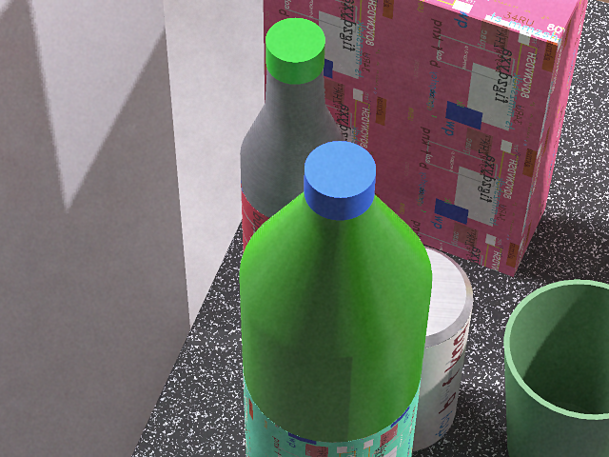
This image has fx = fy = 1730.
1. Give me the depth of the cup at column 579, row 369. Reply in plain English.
About 987 millimeters from the camera.
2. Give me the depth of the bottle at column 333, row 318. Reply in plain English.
It's roughly 752 millimeters from the lens.
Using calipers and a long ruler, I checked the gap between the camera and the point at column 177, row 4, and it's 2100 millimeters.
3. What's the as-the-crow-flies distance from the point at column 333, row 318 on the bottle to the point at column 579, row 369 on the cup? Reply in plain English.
It comes to 285 millimeters.
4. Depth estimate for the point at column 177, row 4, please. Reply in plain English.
2100 millimeters from the camera.
